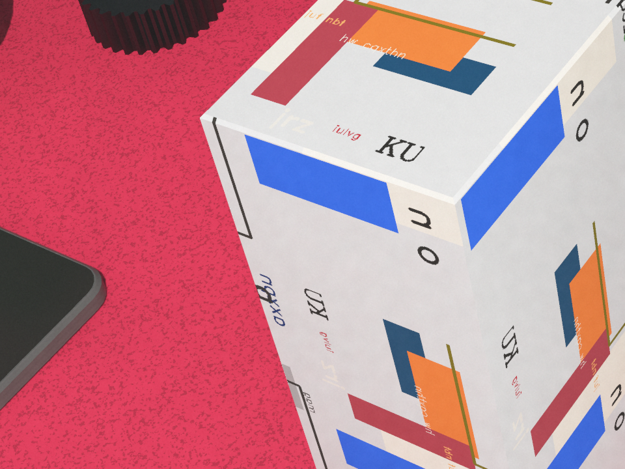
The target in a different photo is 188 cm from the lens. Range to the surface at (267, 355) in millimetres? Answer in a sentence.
The distance between the lens and the surface at (267, 355) is 501 millimetres.
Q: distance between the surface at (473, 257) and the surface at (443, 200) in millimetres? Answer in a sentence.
The surface at (473, 257) and the surface at (443, 200) are 16 millimetres apart.
